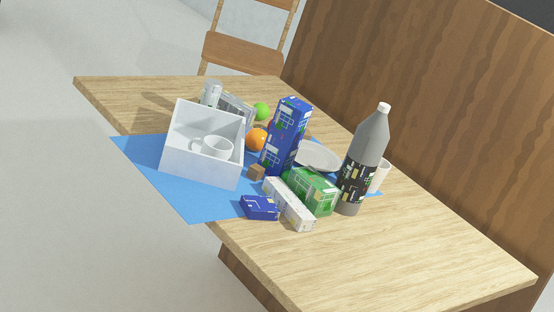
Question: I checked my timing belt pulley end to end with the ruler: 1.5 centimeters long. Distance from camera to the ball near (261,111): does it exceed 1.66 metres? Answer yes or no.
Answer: yes

